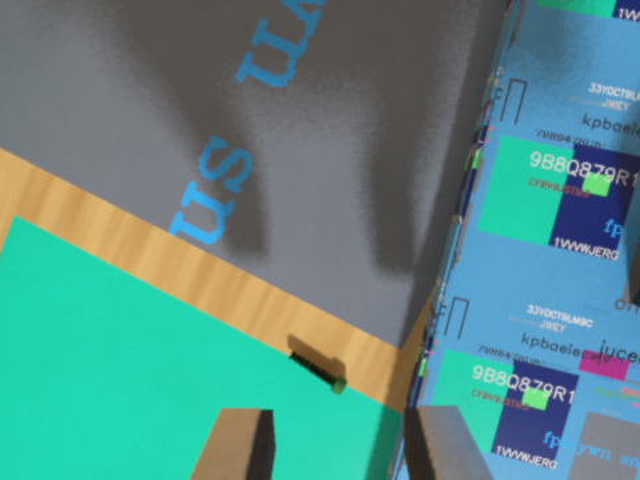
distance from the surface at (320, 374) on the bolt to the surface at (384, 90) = 7.6 cm
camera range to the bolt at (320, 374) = 12.3 cm
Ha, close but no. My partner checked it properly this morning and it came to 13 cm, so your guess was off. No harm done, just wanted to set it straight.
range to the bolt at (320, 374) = 13 cm
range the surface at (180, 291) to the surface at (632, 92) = 12.8 cm
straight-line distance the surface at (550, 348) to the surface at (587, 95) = 6.1 cm
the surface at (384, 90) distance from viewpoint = 12.5 cm
